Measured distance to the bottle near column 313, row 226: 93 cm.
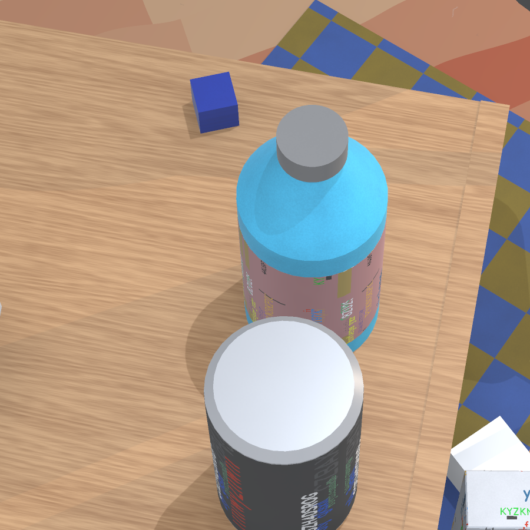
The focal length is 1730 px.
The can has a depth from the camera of 88.5 cm.
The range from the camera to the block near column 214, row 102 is 112.2 cm.
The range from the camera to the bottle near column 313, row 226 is 93 cm.
